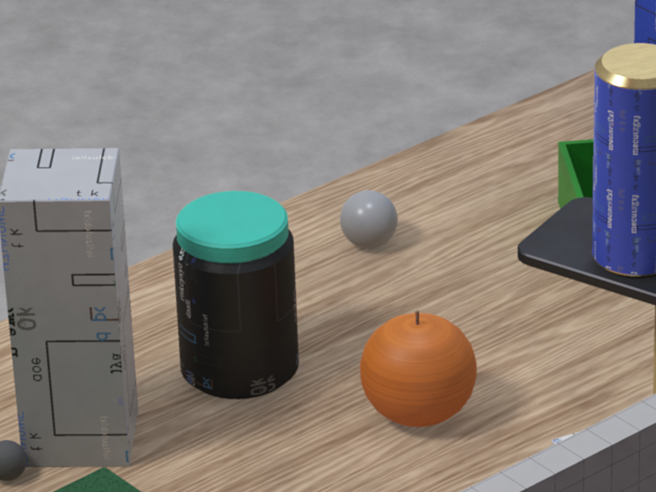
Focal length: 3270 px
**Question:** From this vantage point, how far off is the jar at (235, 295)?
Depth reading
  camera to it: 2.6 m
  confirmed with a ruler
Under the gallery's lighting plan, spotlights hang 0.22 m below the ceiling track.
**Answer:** 2.6 m

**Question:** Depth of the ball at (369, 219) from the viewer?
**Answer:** ~2.83 m

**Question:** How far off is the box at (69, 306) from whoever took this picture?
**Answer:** ~2.51 m

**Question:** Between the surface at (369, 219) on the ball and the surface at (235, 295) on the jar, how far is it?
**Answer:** ~0.26 m

